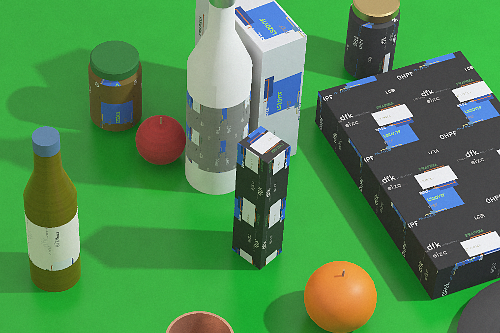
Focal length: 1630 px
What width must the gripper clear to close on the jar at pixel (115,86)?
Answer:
I'd put it at 7 centimetres.
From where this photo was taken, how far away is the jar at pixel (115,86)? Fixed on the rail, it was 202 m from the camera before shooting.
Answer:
About 202 centimetres, going by the photo. Is 202 m a typo?
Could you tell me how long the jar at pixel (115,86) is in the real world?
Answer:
It's 12 centimetres long.
